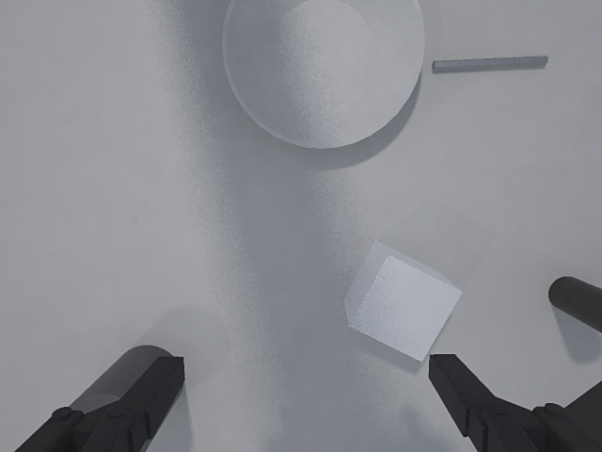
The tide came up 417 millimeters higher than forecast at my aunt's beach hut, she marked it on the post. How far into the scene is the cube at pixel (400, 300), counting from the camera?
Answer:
Roughly 260 millimeters.
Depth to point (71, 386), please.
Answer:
Roughly 338 millimeters.
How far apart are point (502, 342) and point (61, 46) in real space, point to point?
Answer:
Roughly 420 millimeters.
